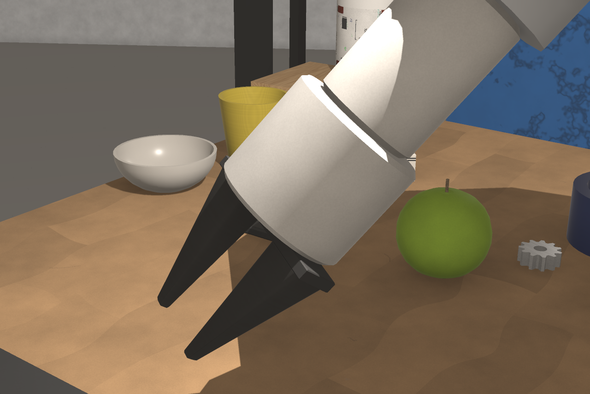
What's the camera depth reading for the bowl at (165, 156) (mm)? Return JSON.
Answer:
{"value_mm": 895}
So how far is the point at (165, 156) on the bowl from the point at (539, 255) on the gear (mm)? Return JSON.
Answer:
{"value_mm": 391}
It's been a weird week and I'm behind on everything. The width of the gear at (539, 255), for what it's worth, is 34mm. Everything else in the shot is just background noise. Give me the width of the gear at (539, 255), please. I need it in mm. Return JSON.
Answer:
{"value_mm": 34}
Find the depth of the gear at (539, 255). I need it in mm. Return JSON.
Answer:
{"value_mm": 698}
